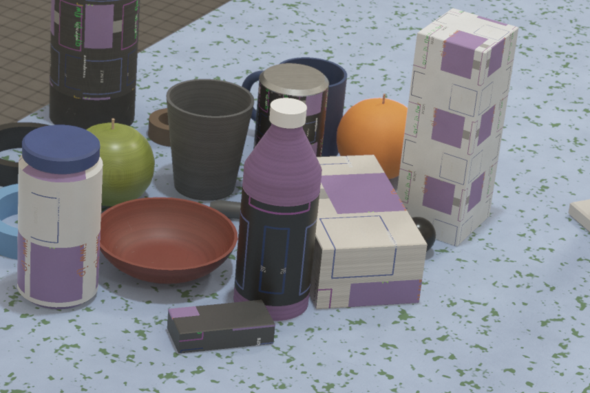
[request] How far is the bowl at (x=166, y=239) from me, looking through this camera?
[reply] 165cm
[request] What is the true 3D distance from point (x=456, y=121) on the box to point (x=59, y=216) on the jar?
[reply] 38cm
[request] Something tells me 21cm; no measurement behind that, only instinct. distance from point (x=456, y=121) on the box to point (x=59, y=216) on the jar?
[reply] 38cm
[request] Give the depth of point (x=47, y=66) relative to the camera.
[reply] 373cm
